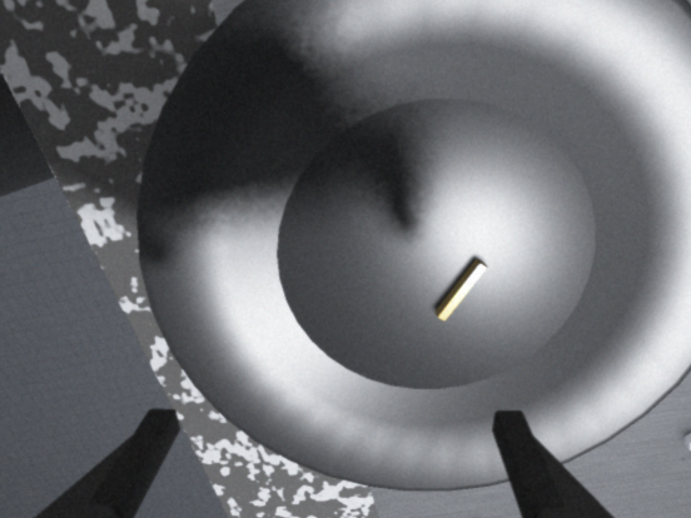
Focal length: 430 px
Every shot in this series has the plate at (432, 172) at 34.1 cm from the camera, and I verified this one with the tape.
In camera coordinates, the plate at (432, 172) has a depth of 34.1 cm.
